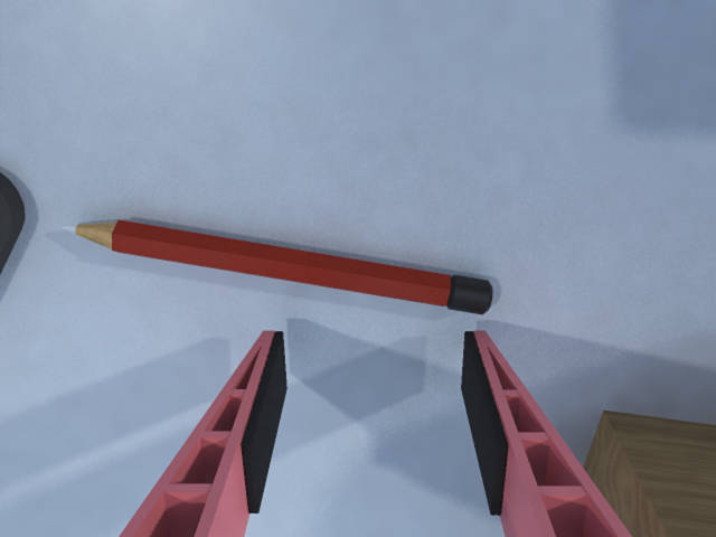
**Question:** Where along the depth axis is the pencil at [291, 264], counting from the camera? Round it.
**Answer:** approx. 0.13 metres

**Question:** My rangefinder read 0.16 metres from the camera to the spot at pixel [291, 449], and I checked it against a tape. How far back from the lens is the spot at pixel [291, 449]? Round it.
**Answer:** 0.16 metres

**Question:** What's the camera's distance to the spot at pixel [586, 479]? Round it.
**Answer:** approx. 0.09 metres

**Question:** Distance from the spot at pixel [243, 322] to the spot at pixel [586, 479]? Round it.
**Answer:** approx. 0.09 metres

